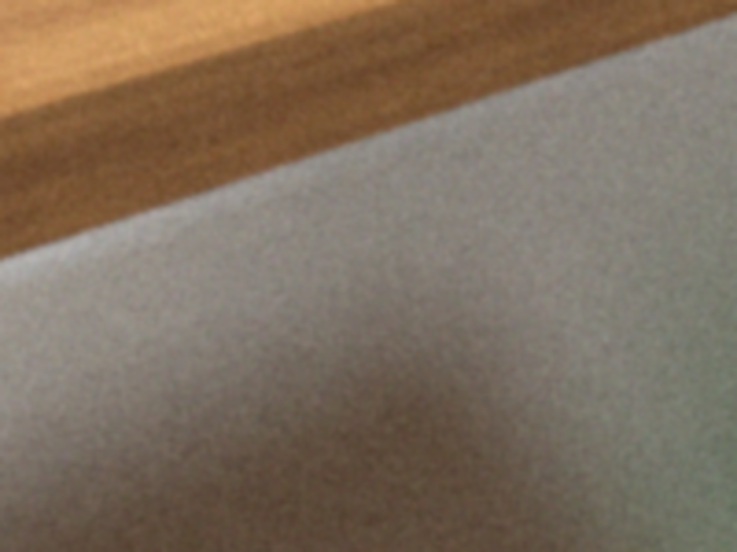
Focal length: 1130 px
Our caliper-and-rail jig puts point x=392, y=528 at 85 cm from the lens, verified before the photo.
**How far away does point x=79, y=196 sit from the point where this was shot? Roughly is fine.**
19 cm

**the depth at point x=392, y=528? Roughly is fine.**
85 cm

